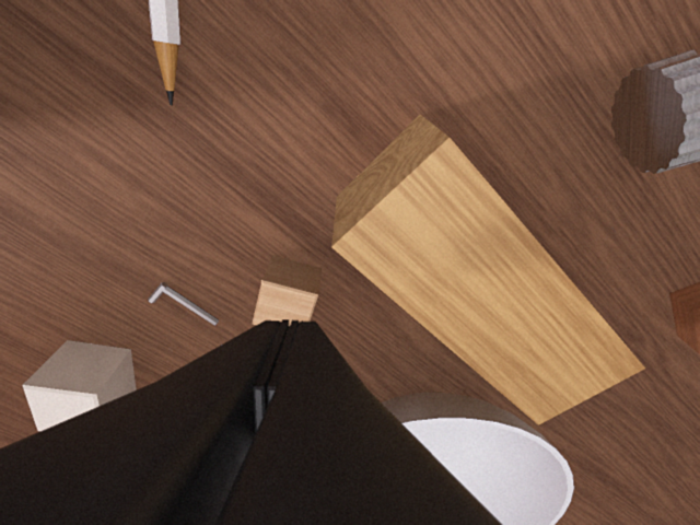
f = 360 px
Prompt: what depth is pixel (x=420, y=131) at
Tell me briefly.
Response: Looks like 13.2 cm.

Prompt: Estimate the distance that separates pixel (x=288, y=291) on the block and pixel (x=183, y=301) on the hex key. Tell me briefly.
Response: About 6.8 cm.

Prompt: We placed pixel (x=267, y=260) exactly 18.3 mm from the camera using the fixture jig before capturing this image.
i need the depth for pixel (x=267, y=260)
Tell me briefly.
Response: Roughly 18.3 cm. The 18.3 mm figure must have the wrong number or unit.

